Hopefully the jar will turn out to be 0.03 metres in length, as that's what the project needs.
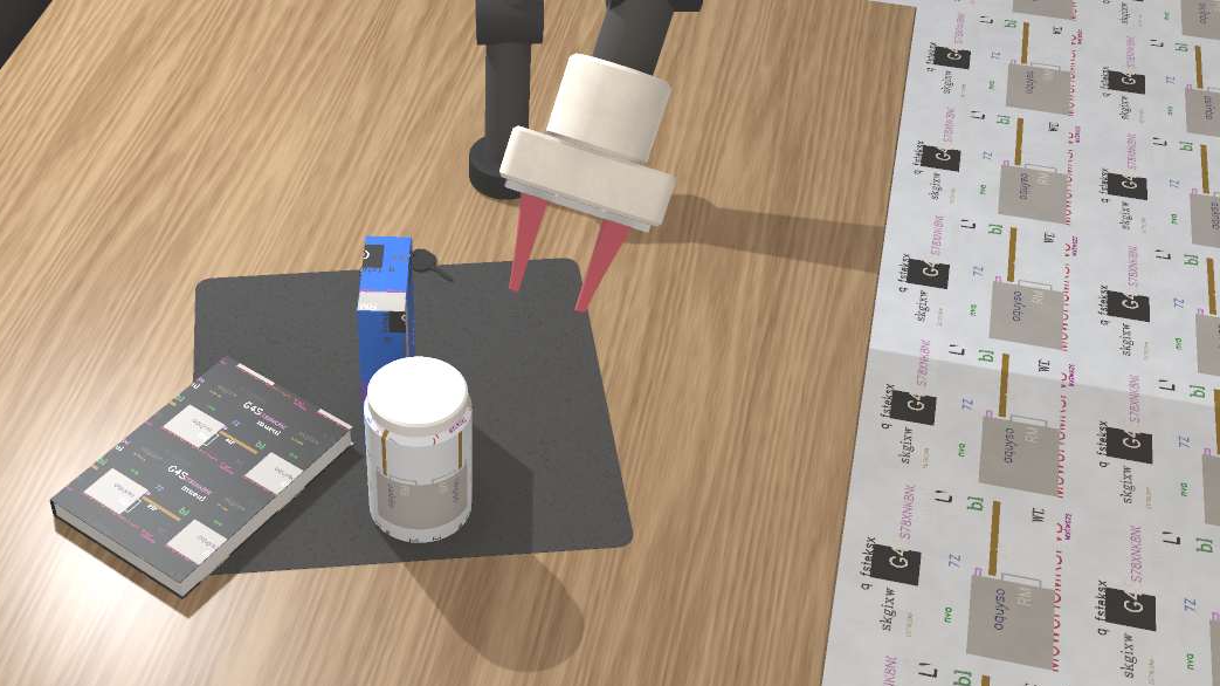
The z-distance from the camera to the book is 1.52 metres.
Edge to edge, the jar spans 0.08 metres.
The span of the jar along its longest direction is 0.16 metres.
